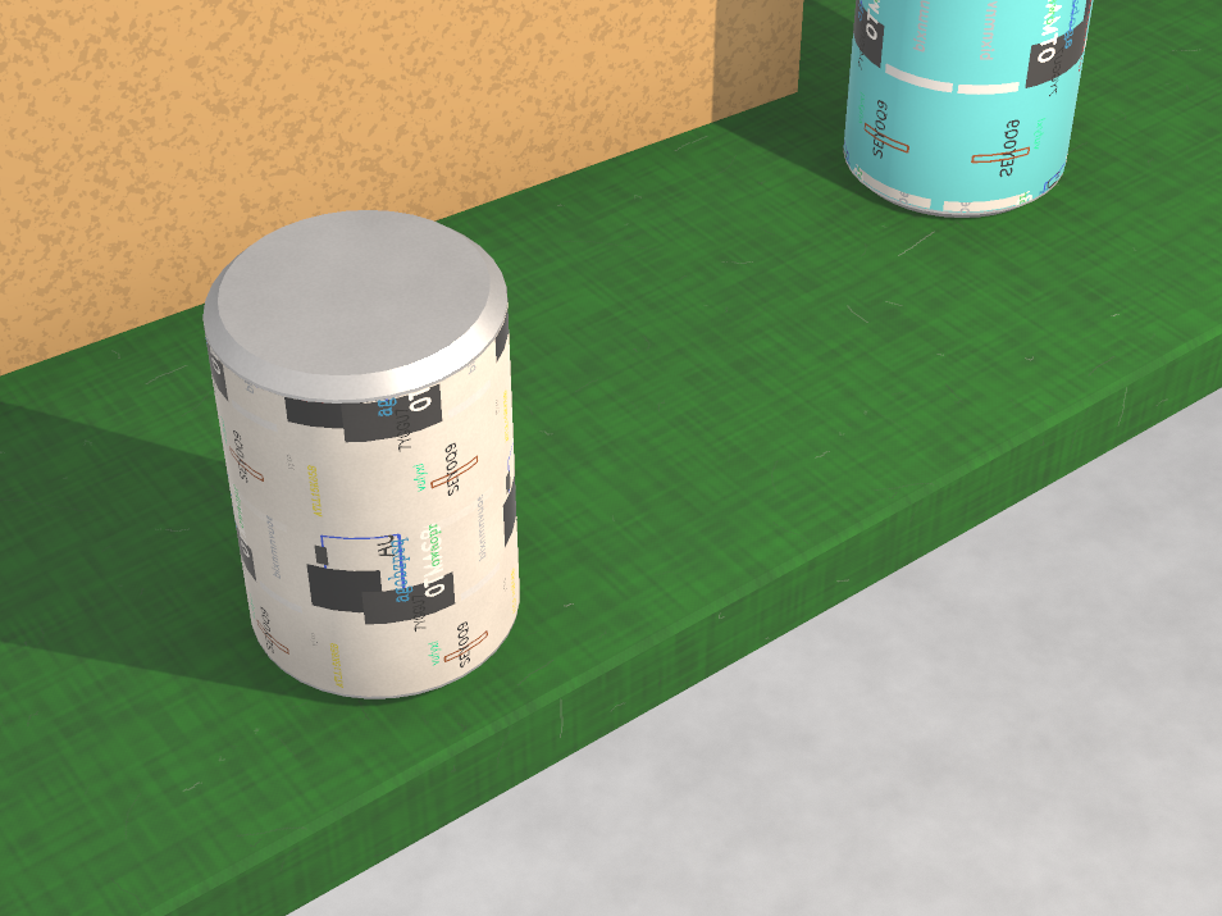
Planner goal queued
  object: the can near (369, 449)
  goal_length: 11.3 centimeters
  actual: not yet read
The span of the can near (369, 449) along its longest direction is 12.6 centimeters.
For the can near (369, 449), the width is 7.1 centimeters.
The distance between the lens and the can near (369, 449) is 49.3 centimeters.
